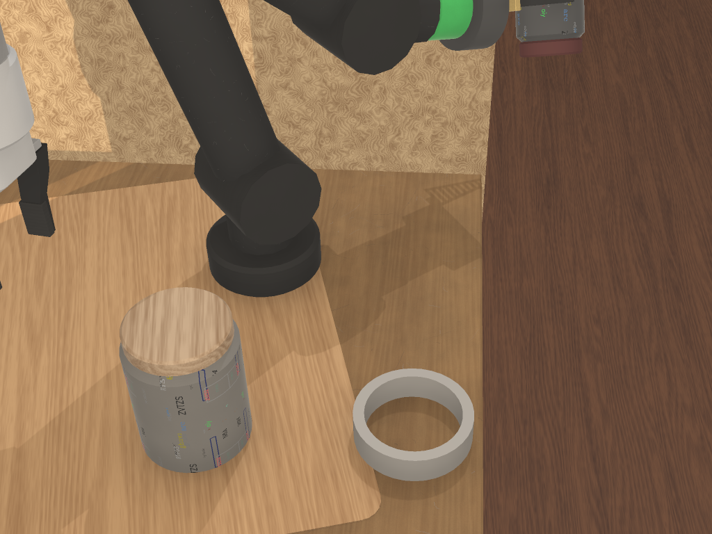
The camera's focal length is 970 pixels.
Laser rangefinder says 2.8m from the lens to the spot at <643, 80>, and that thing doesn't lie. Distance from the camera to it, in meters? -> 2.8 metres
